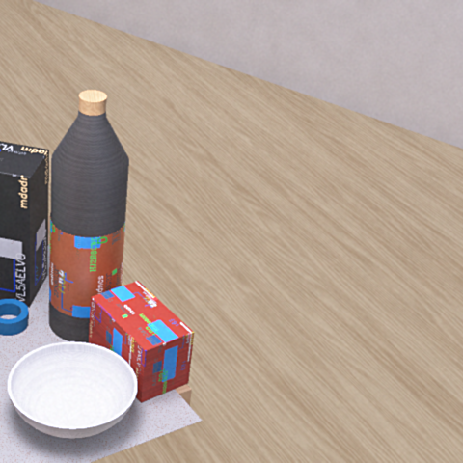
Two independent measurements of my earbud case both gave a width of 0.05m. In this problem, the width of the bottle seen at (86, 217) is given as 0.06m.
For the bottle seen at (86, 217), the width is 0.06m.
